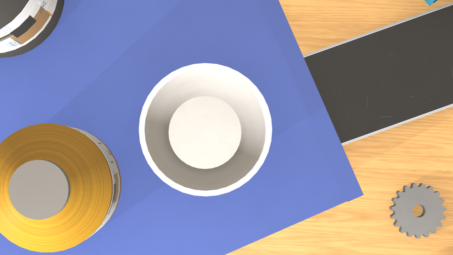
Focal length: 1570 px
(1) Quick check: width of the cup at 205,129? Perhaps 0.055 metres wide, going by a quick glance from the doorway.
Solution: 0.07 metres
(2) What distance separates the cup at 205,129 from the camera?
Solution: 0.929 metres
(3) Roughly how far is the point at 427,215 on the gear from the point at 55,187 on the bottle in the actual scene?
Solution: 0.493 metres
